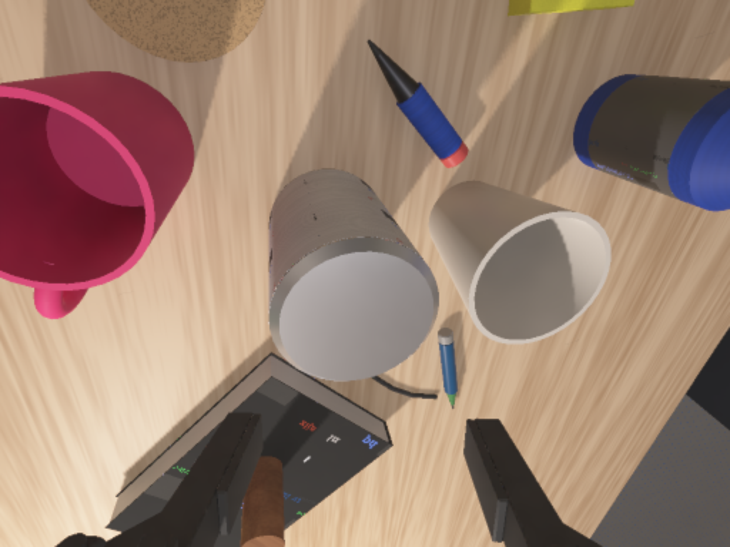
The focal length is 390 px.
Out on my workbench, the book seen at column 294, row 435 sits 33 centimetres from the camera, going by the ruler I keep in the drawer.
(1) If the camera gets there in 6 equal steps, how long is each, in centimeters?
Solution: That would be 5.5 centimetres.
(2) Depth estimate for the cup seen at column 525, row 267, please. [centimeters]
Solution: The depth is 26.9 centimetres.
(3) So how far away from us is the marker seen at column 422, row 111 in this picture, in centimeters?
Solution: Depth: 23.3 centimetres.
